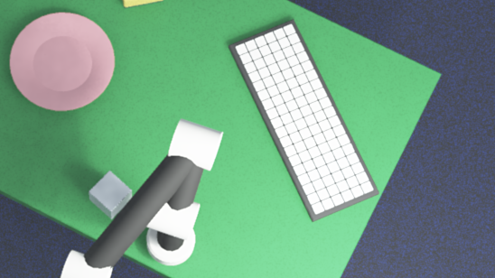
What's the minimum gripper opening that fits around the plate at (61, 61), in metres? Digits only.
0.18
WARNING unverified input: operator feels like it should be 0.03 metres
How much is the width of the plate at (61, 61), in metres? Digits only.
0.18
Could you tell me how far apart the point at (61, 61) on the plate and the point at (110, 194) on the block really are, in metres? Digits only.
0.28
